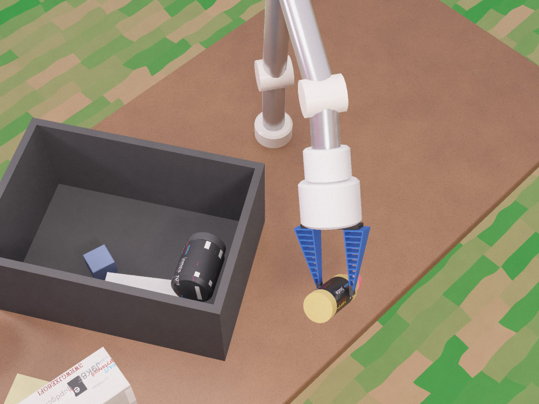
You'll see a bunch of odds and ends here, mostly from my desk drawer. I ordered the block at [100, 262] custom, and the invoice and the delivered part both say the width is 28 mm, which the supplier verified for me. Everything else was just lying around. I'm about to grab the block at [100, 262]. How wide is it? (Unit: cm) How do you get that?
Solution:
Actual size ≈ 2.8 cm, as given
Answer: 2.8 cm
